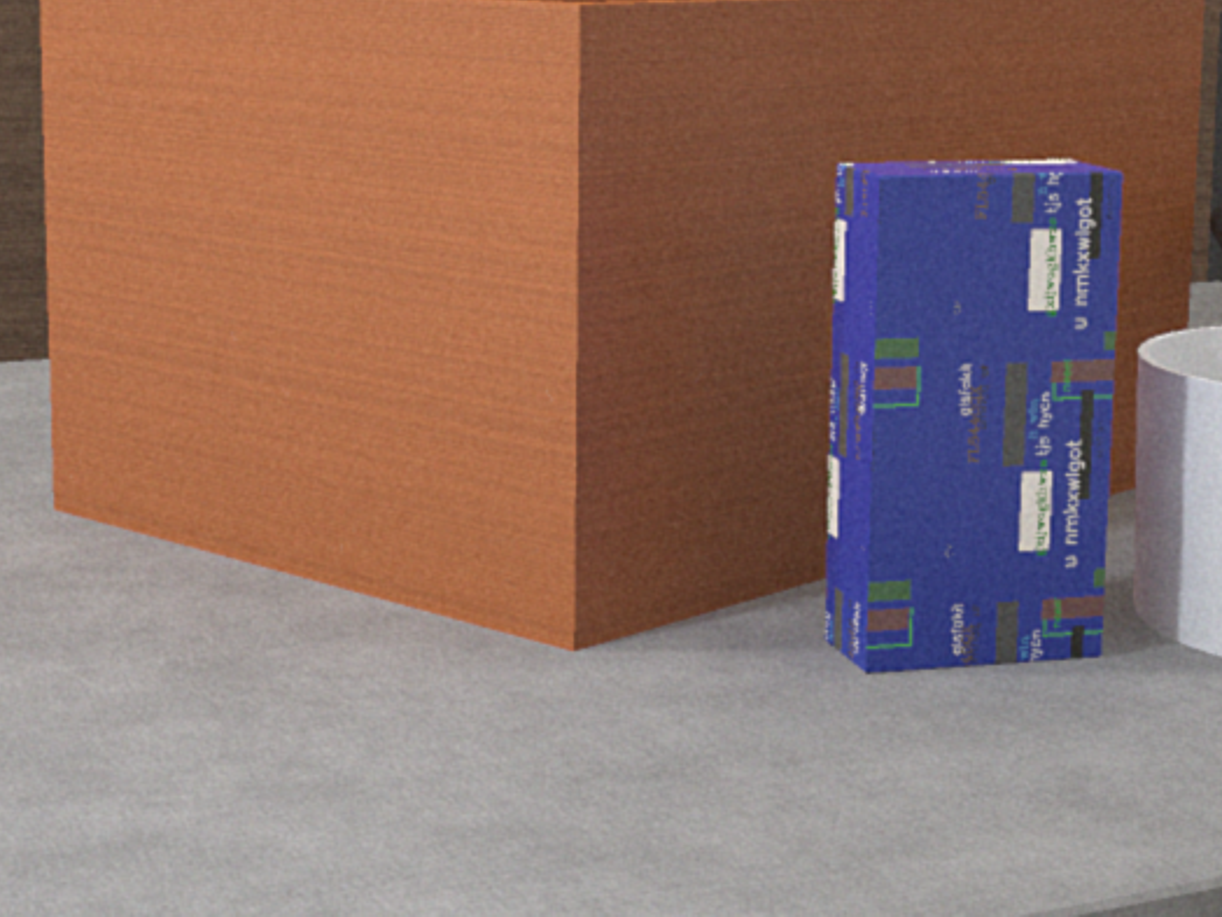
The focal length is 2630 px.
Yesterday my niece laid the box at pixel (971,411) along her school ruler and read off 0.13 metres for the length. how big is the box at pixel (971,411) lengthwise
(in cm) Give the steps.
Physical span ≈ 13.0 cm (from the question)
Answer: 13.0 cm
